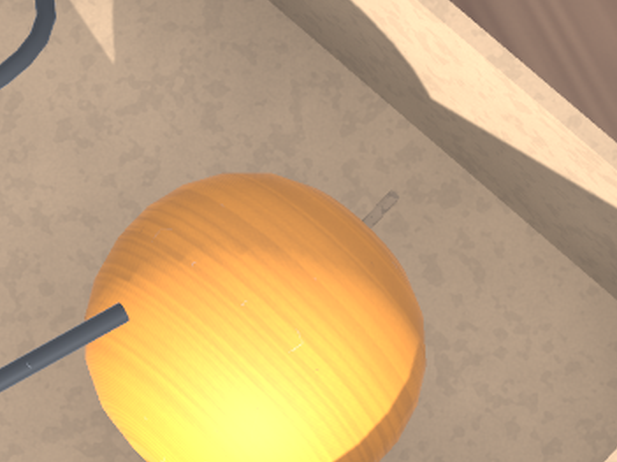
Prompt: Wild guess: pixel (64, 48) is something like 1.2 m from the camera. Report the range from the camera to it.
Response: Around 0.8 m.

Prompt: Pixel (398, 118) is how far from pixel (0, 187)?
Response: Around 0.086 m.

